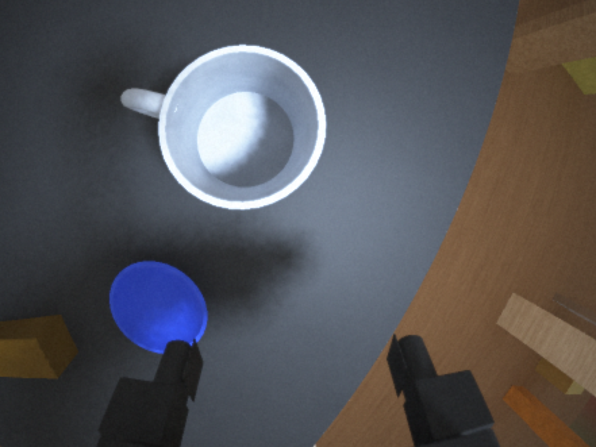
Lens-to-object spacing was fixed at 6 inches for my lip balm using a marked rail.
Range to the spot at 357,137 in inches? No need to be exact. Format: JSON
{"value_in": 9}
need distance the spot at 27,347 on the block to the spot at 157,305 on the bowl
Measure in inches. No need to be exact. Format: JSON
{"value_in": 5}
